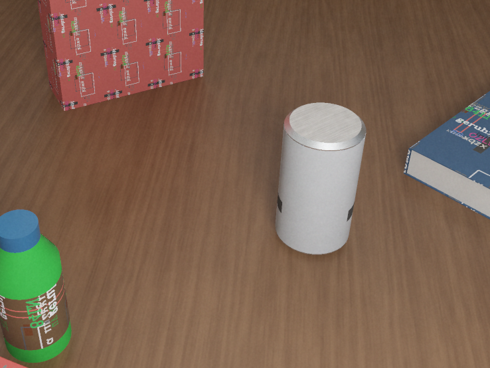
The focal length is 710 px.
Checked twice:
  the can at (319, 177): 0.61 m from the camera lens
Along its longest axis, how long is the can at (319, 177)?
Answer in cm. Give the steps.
Depth = 61.0 cm (from the question)
Edges: (313, 254), (327, 103)
Span in the image = √((327 − 313)² + (254 − 103)²) = 152 px
Physical span = depth × span in the image ÷ focal length = 61.0 × 152 ÷ 710 = 13.1 cm
